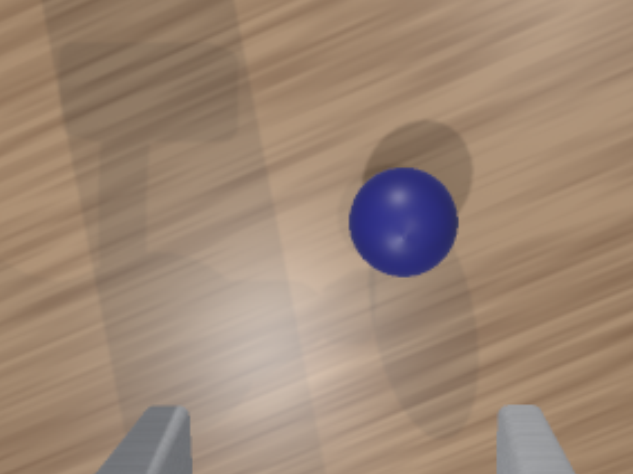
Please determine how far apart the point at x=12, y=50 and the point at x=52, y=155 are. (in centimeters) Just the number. 4
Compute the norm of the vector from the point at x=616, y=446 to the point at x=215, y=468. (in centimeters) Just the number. 17
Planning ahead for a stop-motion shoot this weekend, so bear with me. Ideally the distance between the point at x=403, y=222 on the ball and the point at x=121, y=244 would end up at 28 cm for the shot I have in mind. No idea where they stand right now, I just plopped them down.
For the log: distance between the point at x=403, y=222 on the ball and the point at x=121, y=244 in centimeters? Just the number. 12
